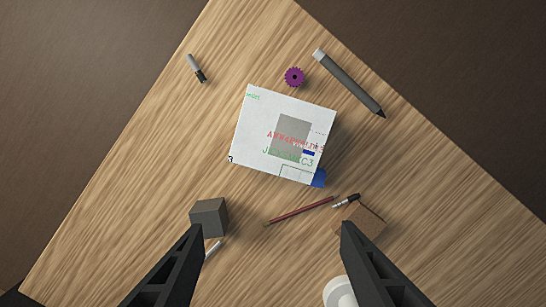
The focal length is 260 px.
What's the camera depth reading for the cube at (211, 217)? 0.392 meters
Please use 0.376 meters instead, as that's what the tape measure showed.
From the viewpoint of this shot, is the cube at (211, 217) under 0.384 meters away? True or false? true
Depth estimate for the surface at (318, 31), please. 0.361 meters
